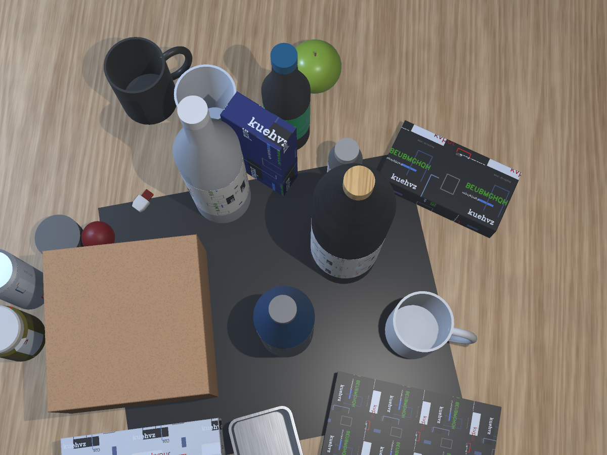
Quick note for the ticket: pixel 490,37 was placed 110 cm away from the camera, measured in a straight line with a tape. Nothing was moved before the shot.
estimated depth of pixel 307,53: 102.4 cm
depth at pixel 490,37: 110 cm
